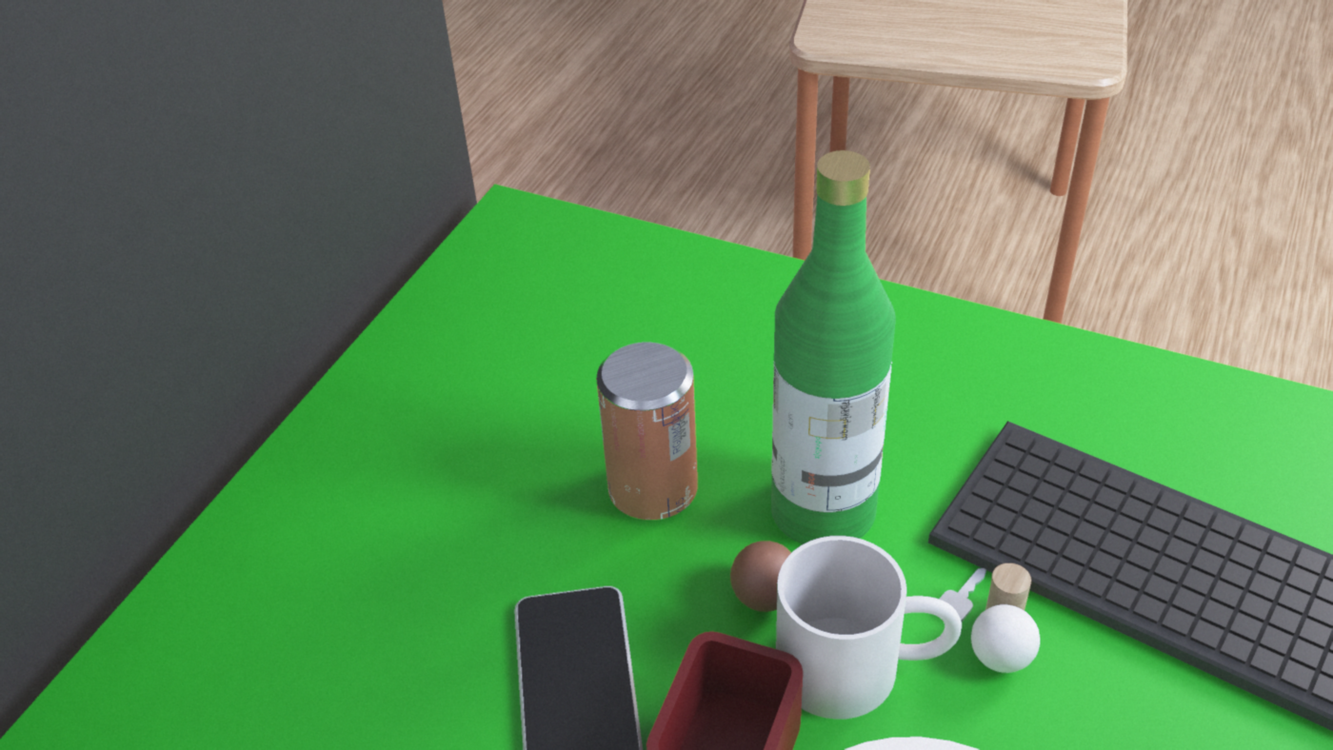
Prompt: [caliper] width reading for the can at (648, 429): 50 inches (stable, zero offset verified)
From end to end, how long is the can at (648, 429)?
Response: 5.2 inches

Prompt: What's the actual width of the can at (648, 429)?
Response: 50 inches can't be right. It looks like about 2.5 inches.

